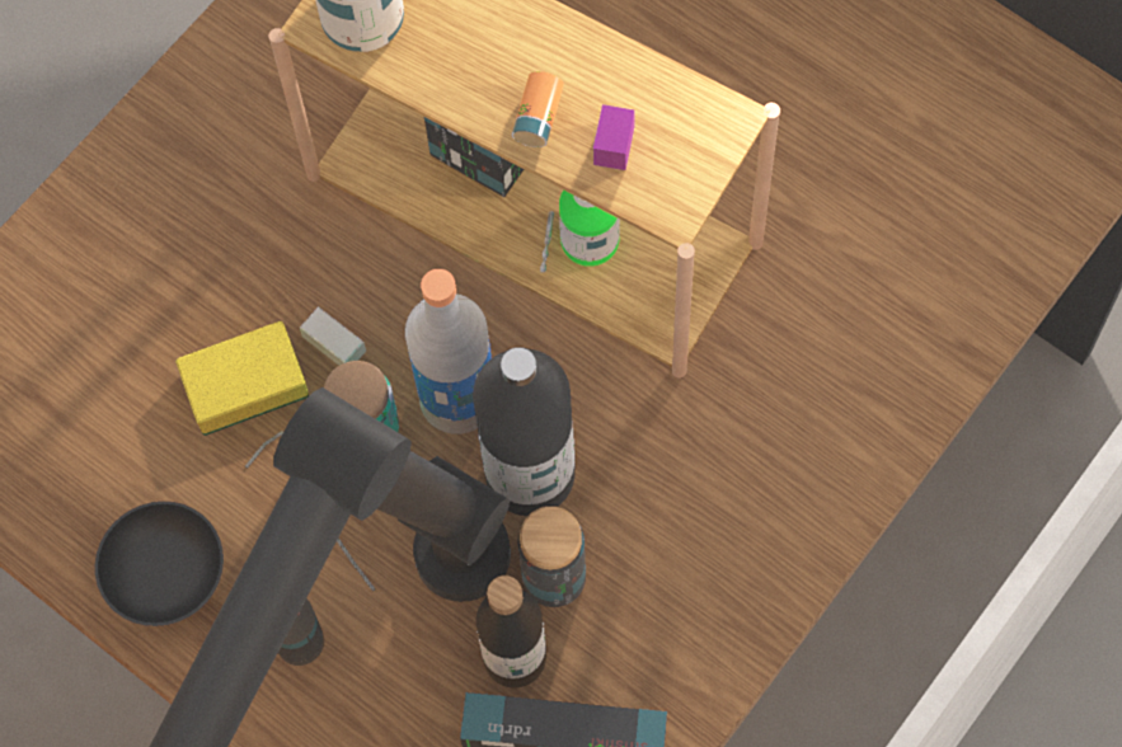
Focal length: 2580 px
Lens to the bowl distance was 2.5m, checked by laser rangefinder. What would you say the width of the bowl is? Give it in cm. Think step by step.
Depth ≈ 250.0 cm (as stated)
Endpoints: (112, 609), (204, 517)
Size in the image = √((204 - 112)² + (609 - 517)²) = 130 px
True size = depth × size in the image / focal length = 250.0 × 130 / 2580 = 12.6 cm
